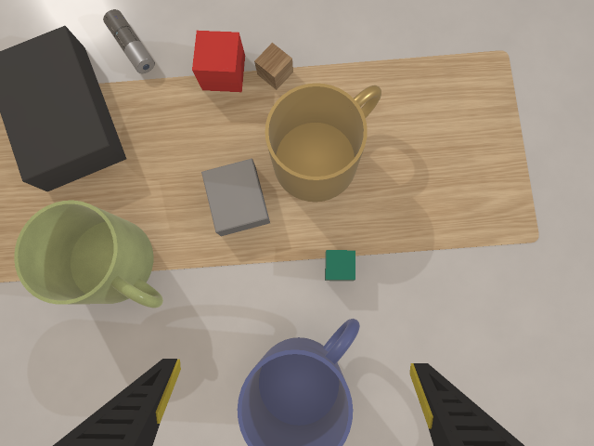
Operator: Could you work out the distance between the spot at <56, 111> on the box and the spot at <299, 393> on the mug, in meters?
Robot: 0.351 m
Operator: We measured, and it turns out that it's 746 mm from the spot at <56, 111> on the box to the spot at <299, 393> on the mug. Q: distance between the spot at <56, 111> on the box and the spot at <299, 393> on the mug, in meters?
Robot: 0.746 m
